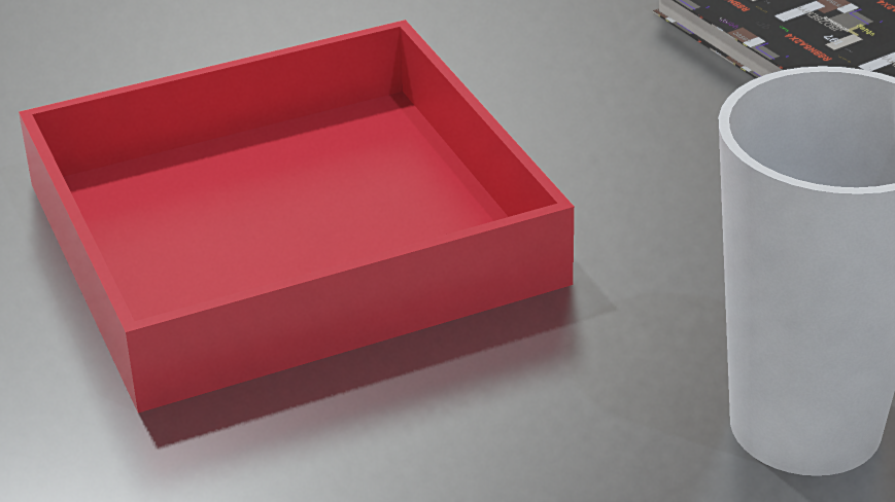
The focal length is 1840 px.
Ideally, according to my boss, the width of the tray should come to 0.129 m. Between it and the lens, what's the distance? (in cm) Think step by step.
Actual span ≈ 16.3 cm
Edges: (69, 264), (509, 135)
Apparent span = sqrt((509 - 69)^2 + (264 - 135)^2) = 459 px
Depth = focal length * actual span / apparent span = 1840 * 16.3 / 459 = 65.3 cm
